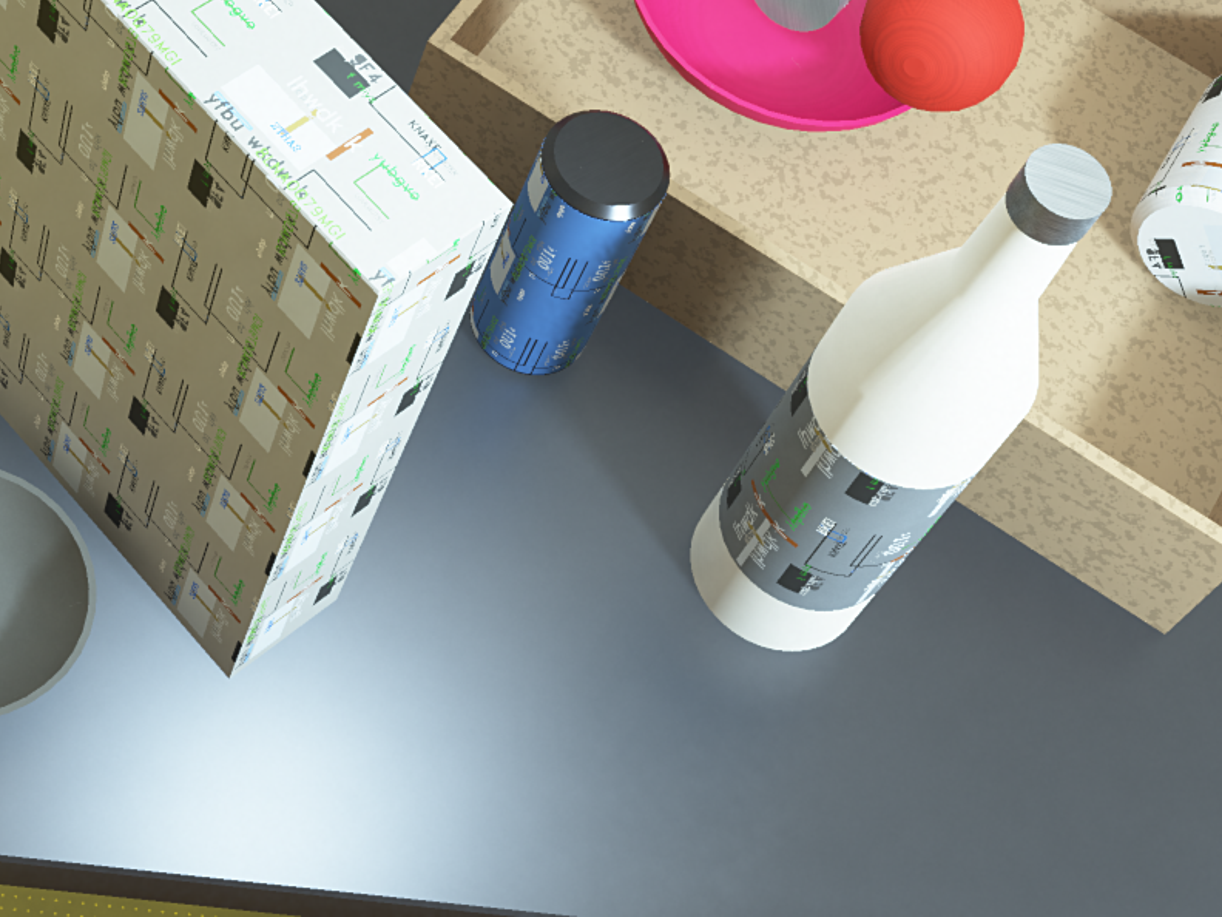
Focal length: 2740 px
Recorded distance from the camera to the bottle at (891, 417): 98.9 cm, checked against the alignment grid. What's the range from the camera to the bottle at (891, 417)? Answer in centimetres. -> 98.9 cm.
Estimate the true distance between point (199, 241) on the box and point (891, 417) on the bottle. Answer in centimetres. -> Approximately 26.5 cm.
